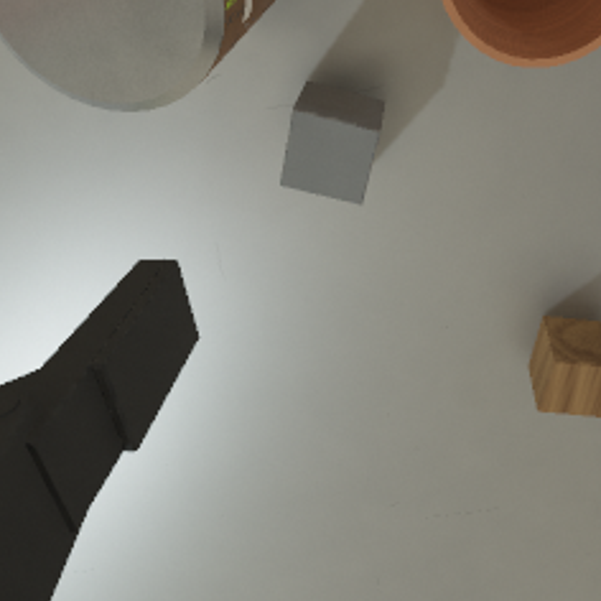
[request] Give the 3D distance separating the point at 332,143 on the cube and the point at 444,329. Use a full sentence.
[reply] Measured in 3D, the distance from the point at 332,143 on the cube to the point at 444,329 is 0.151 m.
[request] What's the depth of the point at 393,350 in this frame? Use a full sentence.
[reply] Relative to the camera, the point at 393,350 sits at a depth of 0.397 m.
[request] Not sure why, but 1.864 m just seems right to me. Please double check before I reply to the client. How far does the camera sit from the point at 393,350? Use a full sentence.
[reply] Measured from the camera, the point at 393,350 is 0.397 m away.
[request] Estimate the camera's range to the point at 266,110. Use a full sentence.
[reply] The distance between the lens and the point at 266,110 is 0.317 m.
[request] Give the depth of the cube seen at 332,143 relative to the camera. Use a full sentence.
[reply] The camera sees the cube seen at 332,143 at a depth of 0.28 m.
